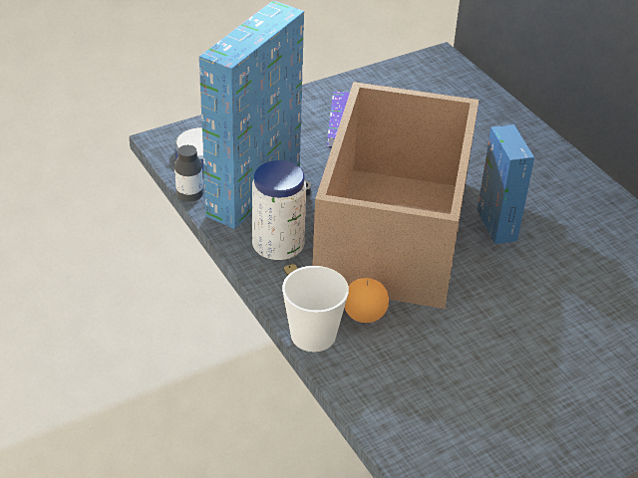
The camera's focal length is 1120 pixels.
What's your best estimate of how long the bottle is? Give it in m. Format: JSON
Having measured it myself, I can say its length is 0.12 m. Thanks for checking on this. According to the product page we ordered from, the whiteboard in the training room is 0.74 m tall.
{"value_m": 0.12}
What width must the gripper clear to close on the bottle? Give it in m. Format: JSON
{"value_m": 0.05}
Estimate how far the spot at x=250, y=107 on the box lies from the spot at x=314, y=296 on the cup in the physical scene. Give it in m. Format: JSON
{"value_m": 0.38}
